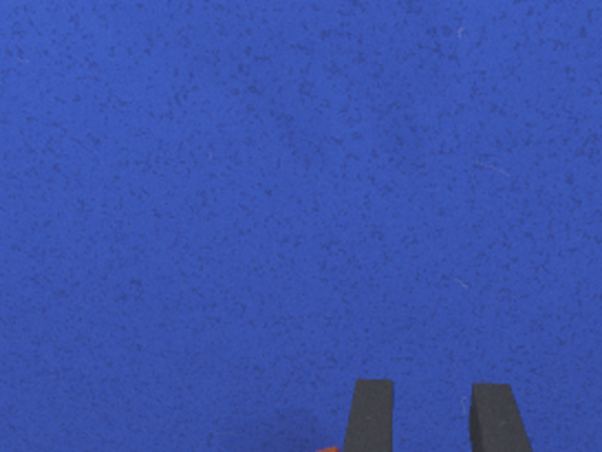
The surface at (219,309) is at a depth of 202 mm.
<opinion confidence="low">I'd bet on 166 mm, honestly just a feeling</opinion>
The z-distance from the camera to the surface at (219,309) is 202 mm.
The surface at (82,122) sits 182 mm from the camera.
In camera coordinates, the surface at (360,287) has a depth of 189 mm.
